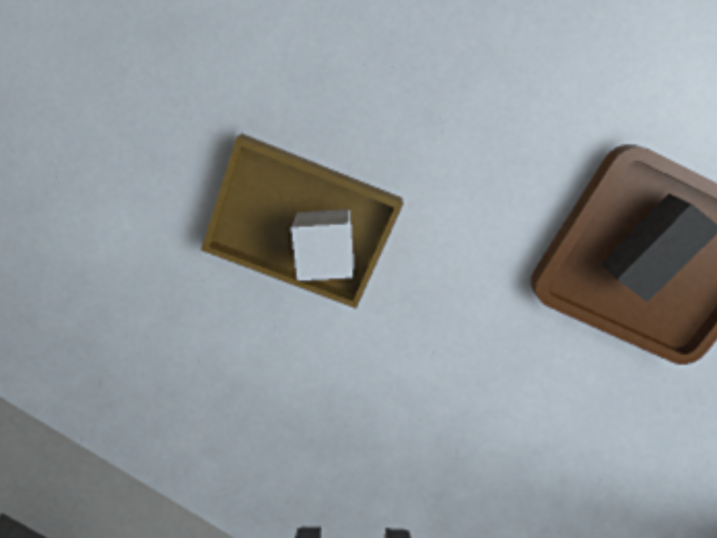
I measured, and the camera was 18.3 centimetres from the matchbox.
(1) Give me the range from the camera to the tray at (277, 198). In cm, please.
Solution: 35
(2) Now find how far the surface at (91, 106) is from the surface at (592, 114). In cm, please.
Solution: 28.5
